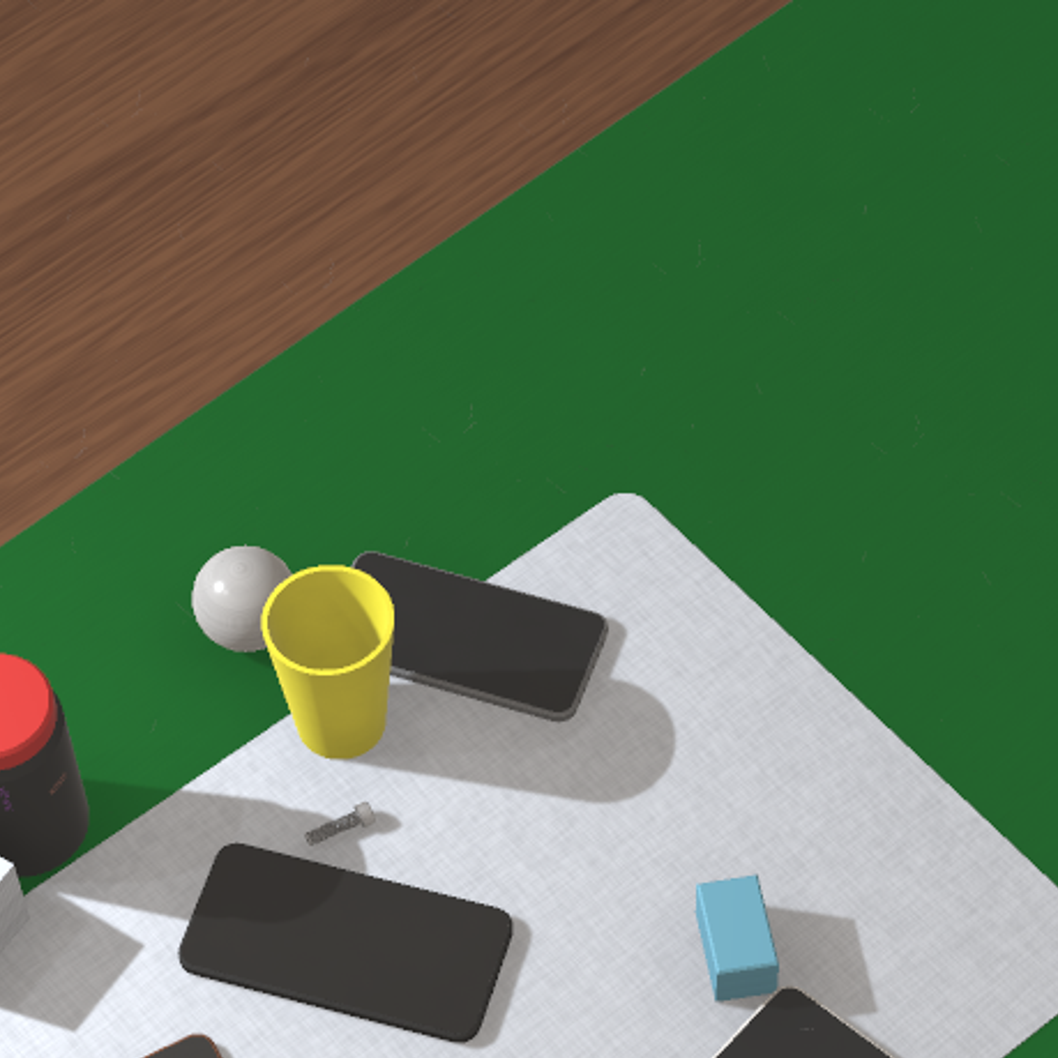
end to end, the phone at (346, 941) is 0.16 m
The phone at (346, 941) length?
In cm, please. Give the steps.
Actual size = 16.0 cm (given)
There's nothing to calculate: the length is 16.0 cm.
